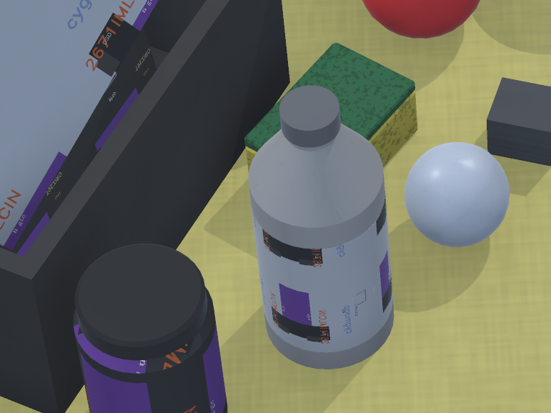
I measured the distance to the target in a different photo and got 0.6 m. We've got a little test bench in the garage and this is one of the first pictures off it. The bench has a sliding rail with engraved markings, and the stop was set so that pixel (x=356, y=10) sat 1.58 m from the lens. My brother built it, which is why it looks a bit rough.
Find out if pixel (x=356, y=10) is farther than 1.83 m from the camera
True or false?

false

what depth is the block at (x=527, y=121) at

1.5 m

